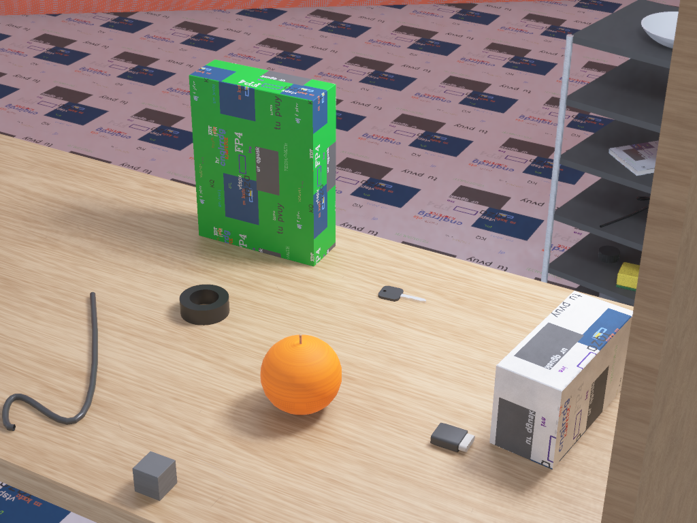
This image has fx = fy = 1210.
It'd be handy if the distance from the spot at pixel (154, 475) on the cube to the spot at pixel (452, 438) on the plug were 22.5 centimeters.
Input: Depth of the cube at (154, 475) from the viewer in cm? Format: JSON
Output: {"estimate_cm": 106.2}
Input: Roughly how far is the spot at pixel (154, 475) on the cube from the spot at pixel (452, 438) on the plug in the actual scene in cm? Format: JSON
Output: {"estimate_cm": 27.8}
